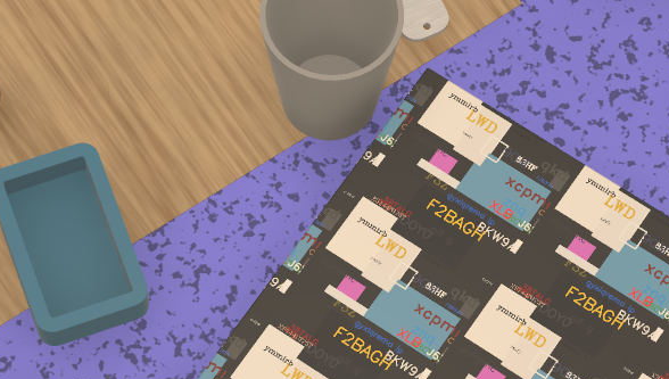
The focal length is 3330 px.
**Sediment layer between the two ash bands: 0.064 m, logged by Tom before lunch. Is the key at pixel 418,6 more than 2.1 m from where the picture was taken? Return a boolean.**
False

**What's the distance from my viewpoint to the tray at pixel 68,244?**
1.7 m

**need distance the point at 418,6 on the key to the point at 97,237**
0.2 m

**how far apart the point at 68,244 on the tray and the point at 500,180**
0.2 m

